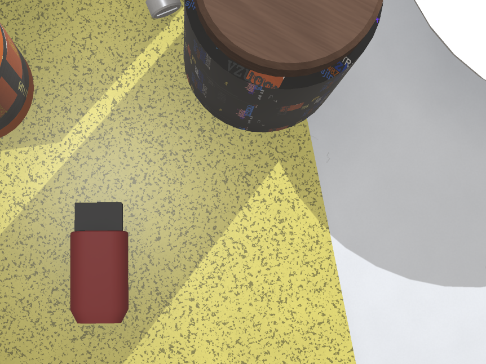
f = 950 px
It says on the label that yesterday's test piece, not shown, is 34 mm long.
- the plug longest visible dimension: 54 mm
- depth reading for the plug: 421 mm
